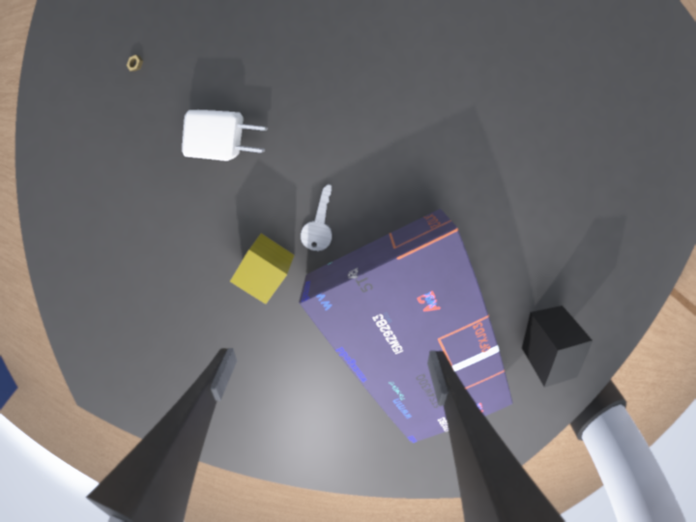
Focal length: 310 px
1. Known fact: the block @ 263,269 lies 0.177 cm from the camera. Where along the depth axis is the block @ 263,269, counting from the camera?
0.177 cm can't be right. It looks like about 0.177 m.
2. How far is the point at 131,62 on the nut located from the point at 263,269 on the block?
around 0.167 m
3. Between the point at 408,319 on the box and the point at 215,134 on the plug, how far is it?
around 0.154 m
